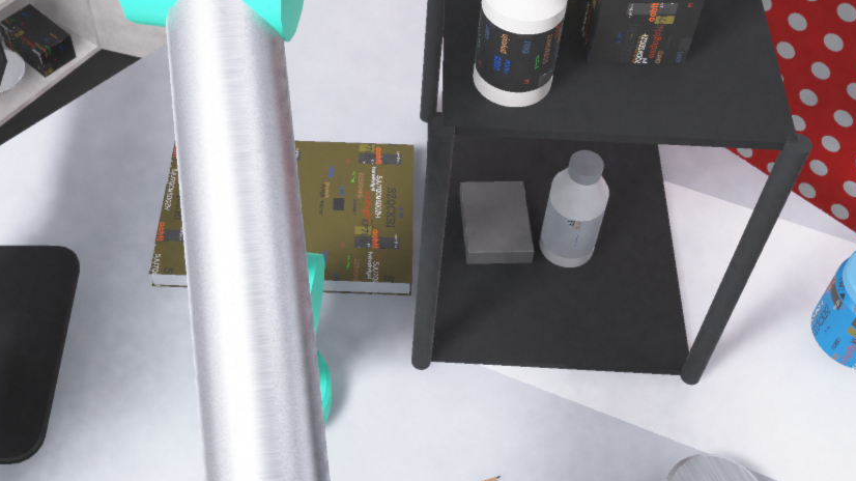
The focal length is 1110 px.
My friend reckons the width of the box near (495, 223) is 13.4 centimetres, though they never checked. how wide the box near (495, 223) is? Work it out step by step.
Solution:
Depth ~ 108.0 cm
Opposite edges: (464, 226), (528, 219)
Size in the image = sqrt((528 - 464)**2 + (226 - 219)**2) = 64 px
True size = depth * size in the image / focal length = 108.0 * 64 / 1110 = 6.2 cm
